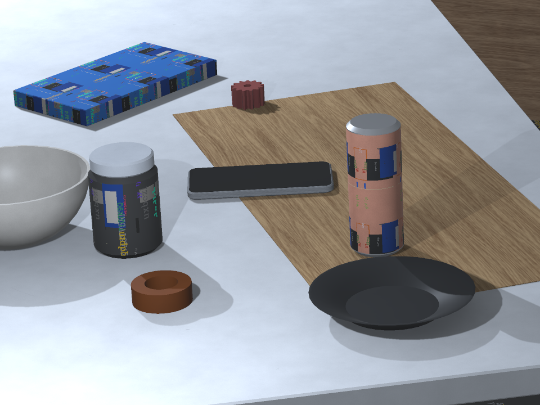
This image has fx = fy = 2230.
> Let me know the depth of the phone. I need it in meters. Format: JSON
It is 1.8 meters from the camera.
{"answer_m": 1.8}
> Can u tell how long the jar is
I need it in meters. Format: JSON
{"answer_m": 0.09}
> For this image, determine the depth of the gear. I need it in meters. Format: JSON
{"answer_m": 1.97}
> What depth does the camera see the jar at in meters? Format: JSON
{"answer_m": 1.66}
